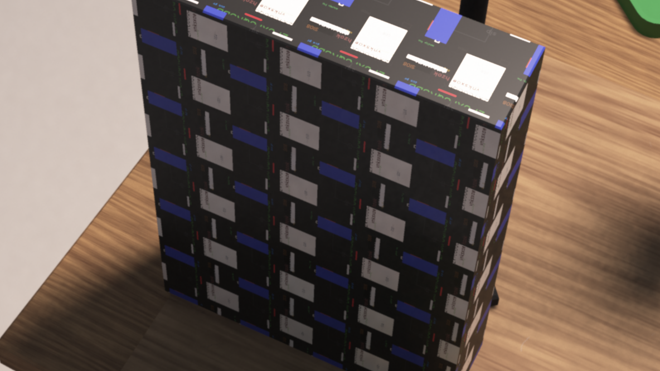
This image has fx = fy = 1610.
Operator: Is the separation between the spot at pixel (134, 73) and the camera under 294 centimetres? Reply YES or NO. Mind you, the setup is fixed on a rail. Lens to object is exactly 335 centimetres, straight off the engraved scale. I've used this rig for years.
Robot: NO
